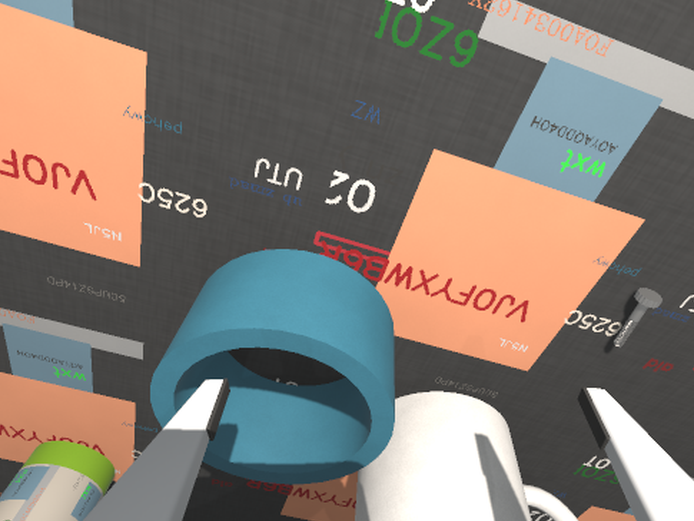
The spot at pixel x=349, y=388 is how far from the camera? 219 millimeters, roughly.
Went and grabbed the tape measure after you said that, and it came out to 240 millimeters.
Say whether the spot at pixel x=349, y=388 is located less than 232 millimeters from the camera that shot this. no
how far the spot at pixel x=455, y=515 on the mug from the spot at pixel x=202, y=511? I get 235 millimeters.
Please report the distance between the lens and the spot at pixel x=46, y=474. It's 287 millimeters away.
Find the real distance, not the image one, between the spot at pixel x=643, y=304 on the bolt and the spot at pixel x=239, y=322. Straight line: 175 millimeters.
